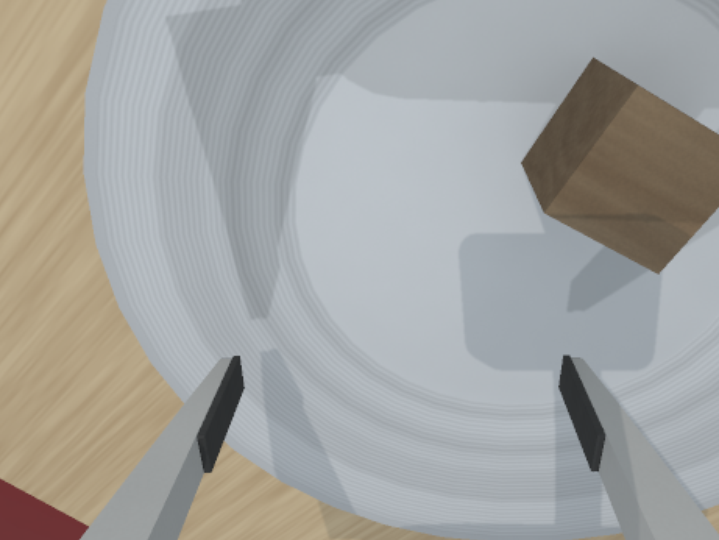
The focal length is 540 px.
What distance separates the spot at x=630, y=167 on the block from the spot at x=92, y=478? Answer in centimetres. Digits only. 24.4
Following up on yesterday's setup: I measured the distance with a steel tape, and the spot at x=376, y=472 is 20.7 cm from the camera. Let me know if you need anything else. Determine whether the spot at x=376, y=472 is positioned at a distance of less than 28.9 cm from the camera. Yes
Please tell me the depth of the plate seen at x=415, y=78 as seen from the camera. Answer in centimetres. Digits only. 14.2
